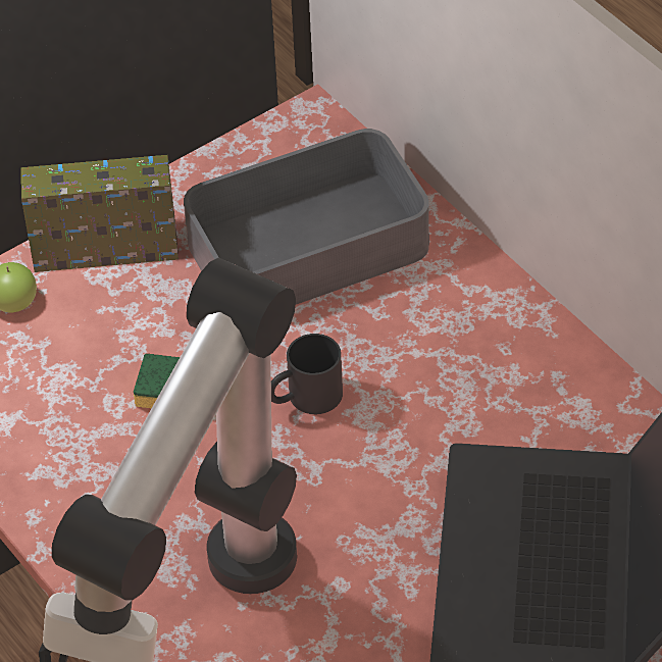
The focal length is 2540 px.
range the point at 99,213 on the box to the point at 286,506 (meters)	0.59
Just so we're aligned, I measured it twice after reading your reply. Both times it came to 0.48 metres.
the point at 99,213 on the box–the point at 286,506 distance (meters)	0.48
